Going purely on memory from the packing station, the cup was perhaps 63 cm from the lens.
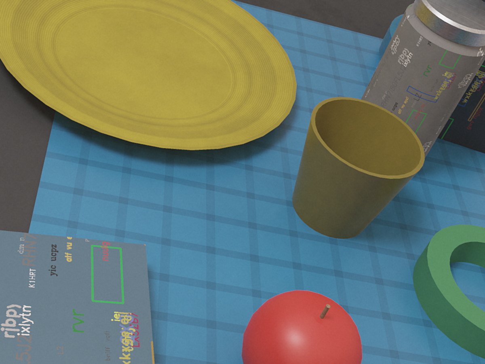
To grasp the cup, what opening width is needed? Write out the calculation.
Depth ≈ 57.4 cm
Edge pixels: (301, 157), (407, 182)
Size in pixels = √((407 − 301)² + (182 − 157)²) = 109 px
Focal length ≈ 810 px
Physical size = depth × size in pixels / focal length = 57.4 × 109 / 810 = 7.7 cm
